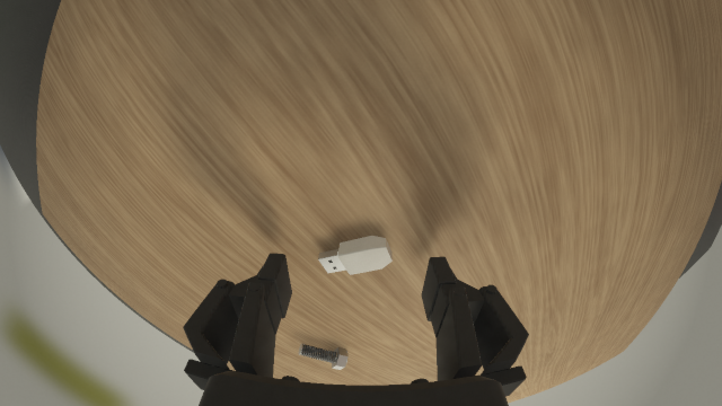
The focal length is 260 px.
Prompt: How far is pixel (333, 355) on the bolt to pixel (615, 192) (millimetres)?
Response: 247

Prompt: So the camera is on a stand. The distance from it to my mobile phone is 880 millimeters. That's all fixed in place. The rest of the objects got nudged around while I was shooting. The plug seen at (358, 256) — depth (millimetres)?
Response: 120

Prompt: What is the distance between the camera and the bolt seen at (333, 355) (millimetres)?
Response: 202

